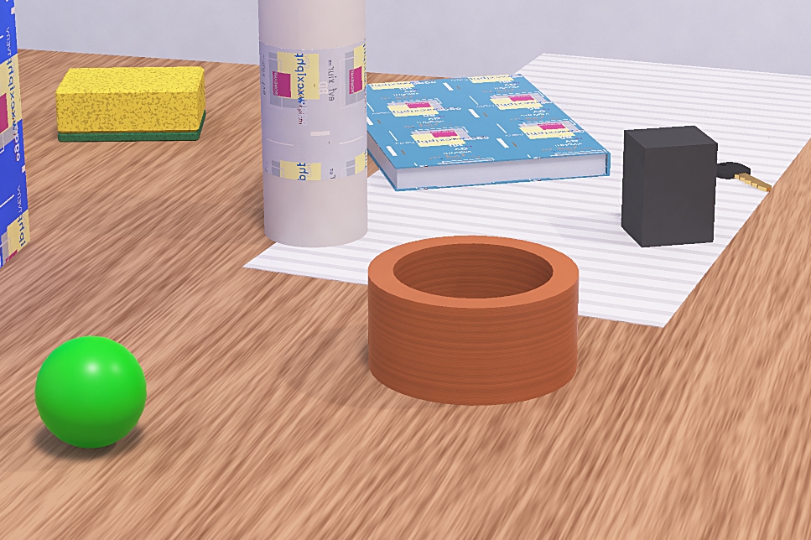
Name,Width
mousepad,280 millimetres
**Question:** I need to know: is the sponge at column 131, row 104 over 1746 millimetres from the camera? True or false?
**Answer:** False

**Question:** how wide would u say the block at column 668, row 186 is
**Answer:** Approximately 52 millimetres

